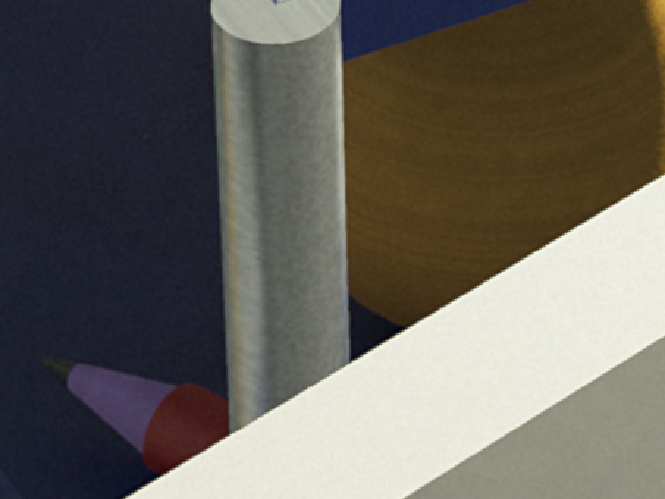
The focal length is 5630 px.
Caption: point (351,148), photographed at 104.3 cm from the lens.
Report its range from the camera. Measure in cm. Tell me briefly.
104.3 cm.
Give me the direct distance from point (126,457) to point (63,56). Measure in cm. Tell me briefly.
12.8 cm
